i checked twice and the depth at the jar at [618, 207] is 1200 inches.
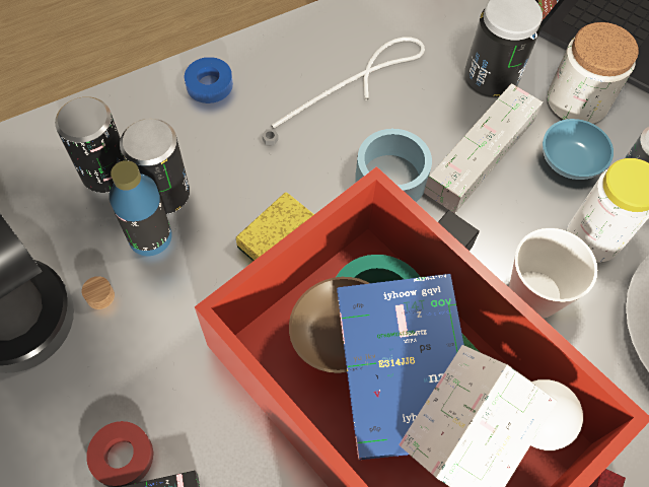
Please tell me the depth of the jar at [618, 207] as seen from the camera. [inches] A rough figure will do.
That 1200 inches doesn't fit this picture. I'd estimate 33 inches.
